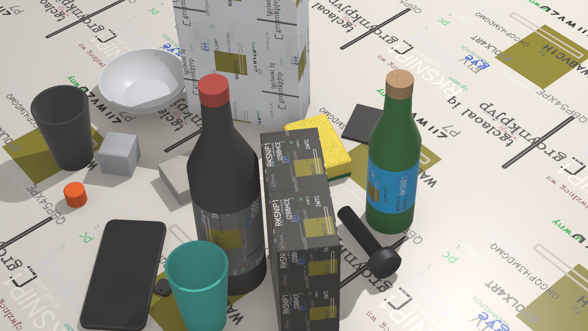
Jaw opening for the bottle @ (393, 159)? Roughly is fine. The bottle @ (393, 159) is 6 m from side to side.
It looks closer to 6 cm, so I'd double-check that 6 m.
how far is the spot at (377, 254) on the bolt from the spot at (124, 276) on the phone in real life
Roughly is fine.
30 cm.
